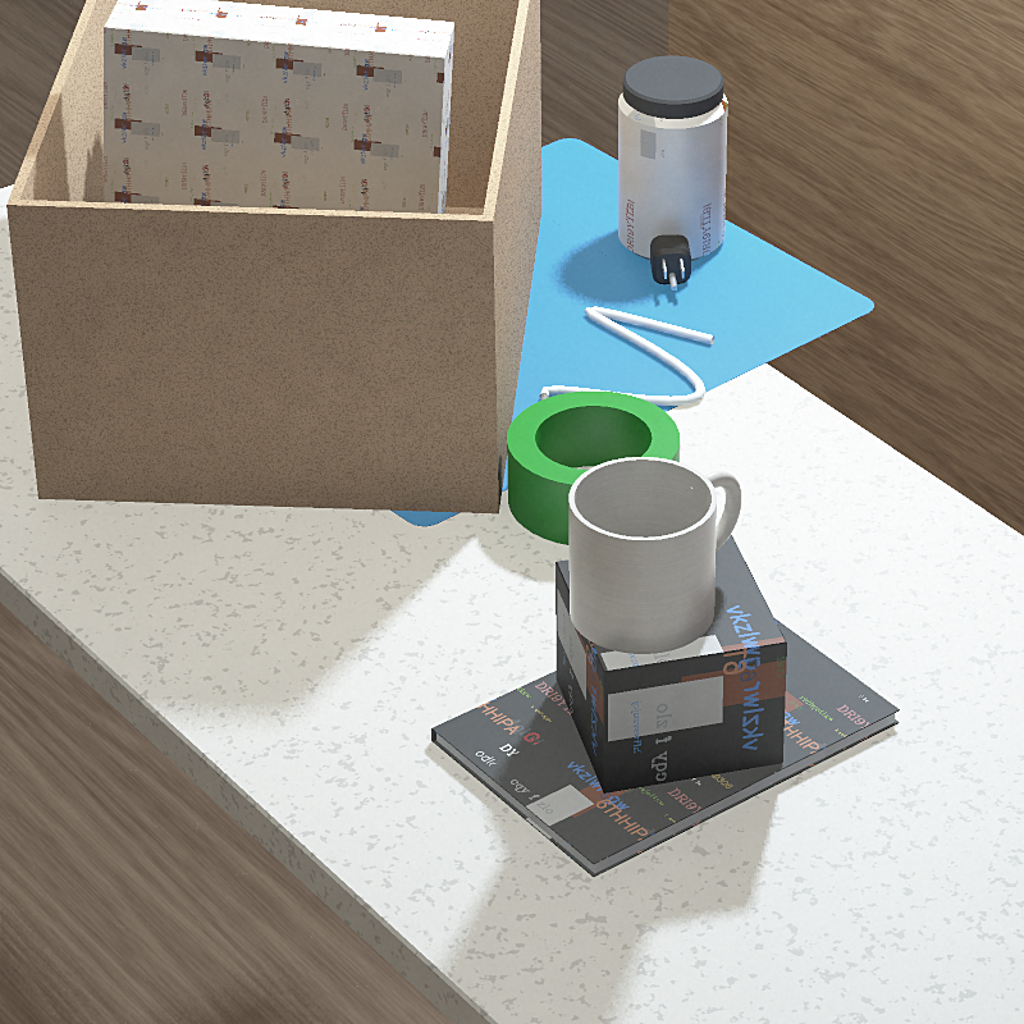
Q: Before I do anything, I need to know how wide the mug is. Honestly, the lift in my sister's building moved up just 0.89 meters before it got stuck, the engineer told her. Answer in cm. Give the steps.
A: Depth ~ 203.1 cm
Opposite edges: (570, 555), (714, 555)
Size in the image = 714 - 570 = 144 px
Focal length ~ 3570 px
Actual size = depth * size in the image / focal length = 203.1 * 144 / 3570 = 8.2 cm
